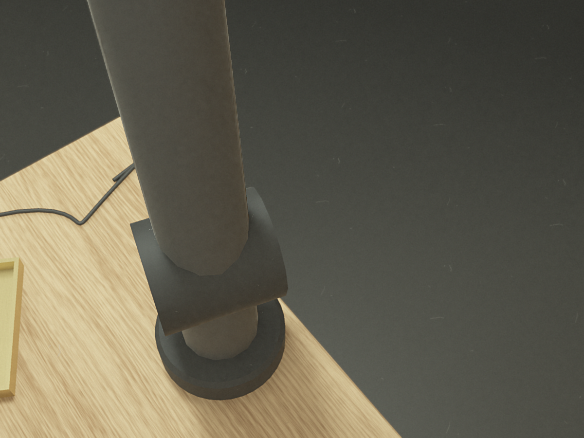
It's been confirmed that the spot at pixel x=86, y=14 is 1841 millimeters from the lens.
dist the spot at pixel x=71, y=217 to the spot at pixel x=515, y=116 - 1207 millimeters
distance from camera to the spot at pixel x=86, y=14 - 1841 millimeters
